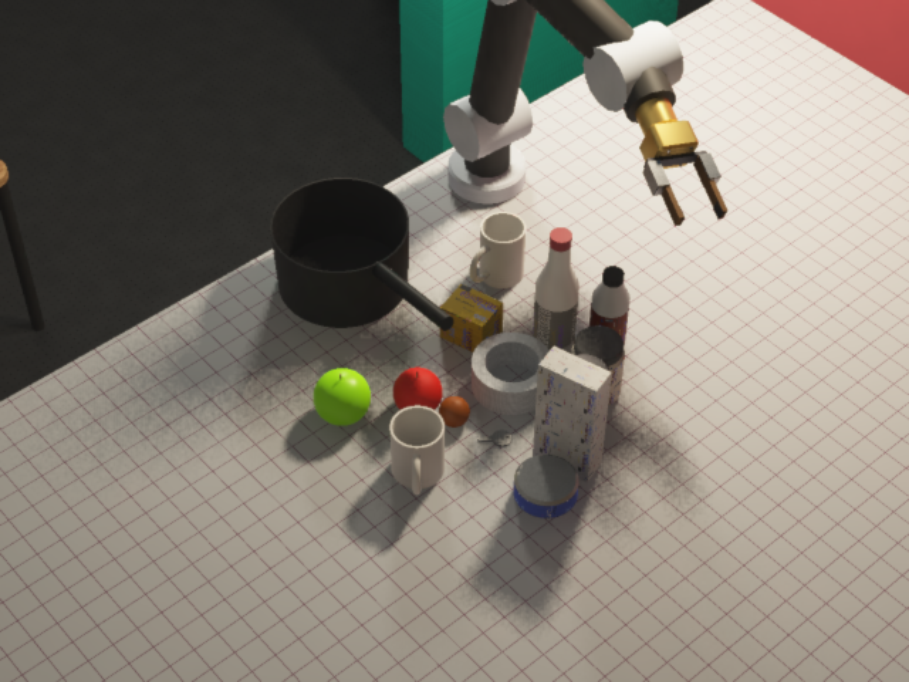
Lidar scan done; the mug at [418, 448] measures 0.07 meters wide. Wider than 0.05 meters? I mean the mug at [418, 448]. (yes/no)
yes
